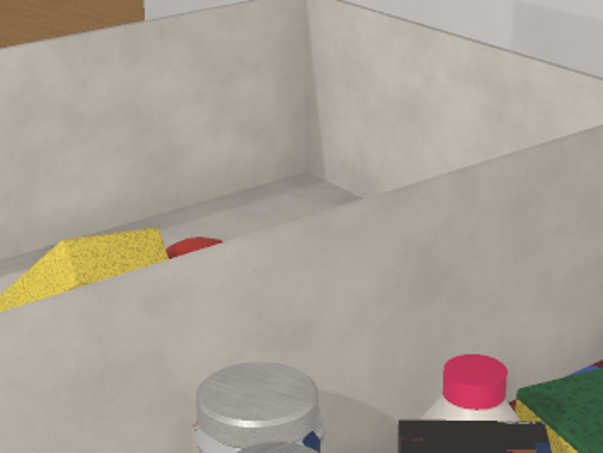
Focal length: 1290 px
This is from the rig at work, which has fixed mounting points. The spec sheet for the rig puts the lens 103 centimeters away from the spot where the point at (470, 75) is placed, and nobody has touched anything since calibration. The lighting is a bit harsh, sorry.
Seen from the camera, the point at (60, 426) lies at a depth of 64 centimeters.
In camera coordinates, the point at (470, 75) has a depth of 103 centimeters.
